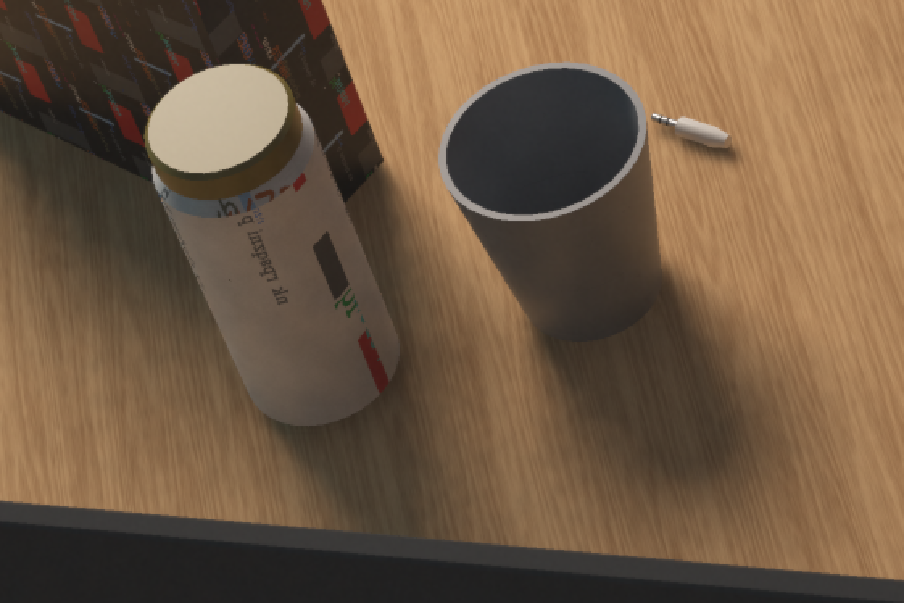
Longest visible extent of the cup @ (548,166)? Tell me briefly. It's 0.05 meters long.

Based on your figure, 0.05 meters.

